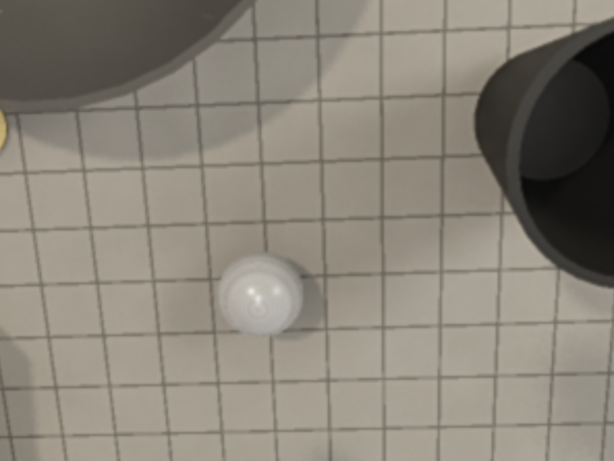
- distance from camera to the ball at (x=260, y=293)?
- 9.1 inches
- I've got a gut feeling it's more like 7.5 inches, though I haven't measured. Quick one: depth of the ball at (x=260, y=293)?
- 9.1 inches
